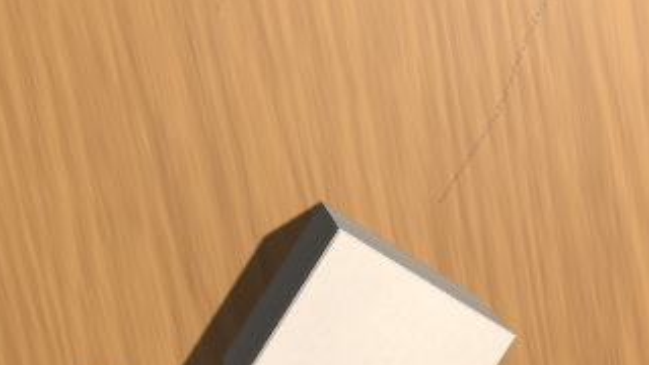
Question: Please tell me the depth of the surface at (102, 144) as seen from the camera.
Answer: approx. 15 centimetres

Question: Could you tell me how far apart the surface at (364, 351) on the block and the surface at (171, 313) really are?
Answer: approx. 3.7 centimetres

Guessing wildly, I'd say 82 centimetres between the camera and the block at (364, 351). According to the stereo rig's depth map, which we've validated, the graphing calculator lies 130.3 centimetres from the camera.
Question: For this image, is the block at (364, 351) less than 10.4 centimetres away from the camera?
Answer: no

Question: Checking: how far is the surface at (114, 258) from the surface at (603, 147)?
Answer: approx. 8.4 centimetres

